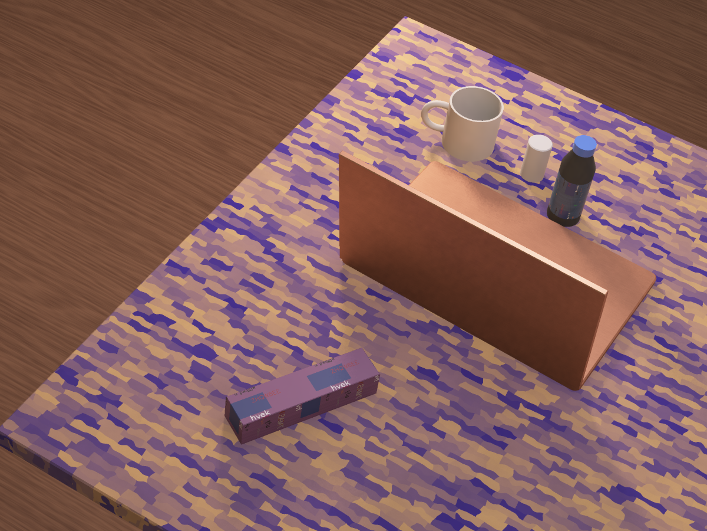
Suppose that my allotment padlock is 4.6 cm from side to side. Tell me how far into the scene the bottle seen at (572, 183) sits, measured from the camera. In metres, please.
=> 1.89
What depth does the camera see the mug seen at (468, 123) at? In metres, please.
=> 1.97
